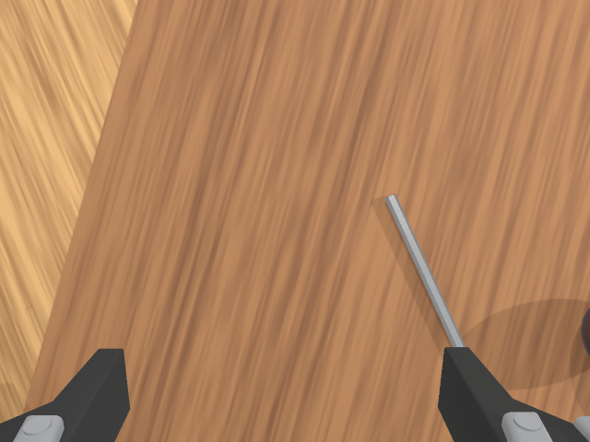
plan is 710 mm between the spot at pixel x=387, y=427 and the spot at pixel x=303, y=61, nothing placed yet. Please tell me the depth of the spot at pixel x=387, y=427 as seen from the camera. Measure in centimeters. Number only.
21
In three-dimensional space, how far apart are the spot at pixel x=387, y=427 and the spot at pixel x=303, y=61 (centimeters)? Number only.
17.1
